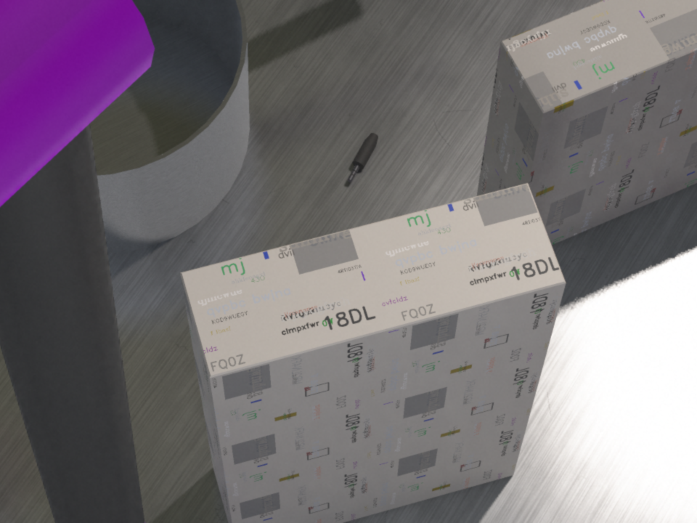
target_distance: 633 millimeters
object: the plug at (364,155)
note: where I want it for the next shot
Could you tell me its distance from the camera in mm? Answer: approx. 1272 millimeters
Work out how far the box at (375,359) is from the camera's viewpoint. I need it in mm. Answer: approx. 937 millimeters
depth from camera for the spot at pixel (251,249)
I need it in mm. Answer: approx. 1249 millimeters
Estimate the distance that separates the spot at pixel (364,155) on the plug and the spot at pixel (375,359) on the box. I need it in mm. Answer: approx. 357 millimeters
